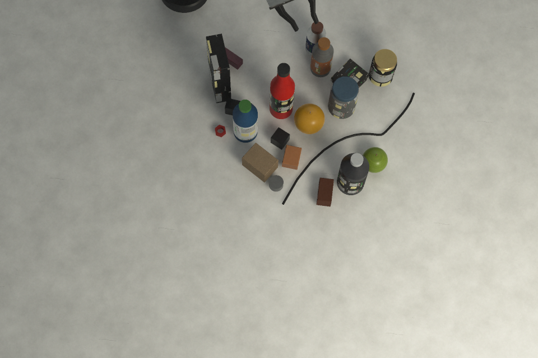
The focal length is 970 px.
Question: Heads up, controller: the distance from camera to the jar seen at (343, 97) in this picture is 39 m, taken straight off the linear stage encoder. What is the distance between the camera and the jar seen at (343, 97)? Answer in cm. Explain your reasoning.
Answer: 39 m can't be right, so I'll go by the picture.
Physical size ~ 6.8 cm
Edges: (329, 94), (356, 100)
Size in pixels = sqrt((356 - 329)**2 + (100 - 94)**2) = 28 px
Distance = focal length * physical size / size in pixels = 970 * 6.8 / 28 = 235.6 cm
